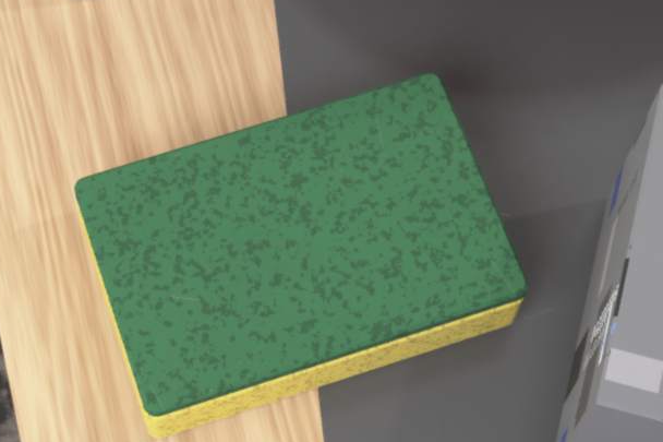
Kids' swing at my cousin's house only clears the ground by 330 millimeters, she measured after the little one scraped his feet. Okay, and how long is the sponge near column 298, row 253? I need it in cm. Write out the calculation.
Distance ~ 49.0 cm
Edges: (109, 311), (488, 189)
Span in the image = sqrt((488 - 109)**2 + (311 - 189)**2) = 398 px
Focal length ~ 1810 px
True span = distance * span in the image / focal length = 49.0 * 398 / 1810 = 10.8 cm
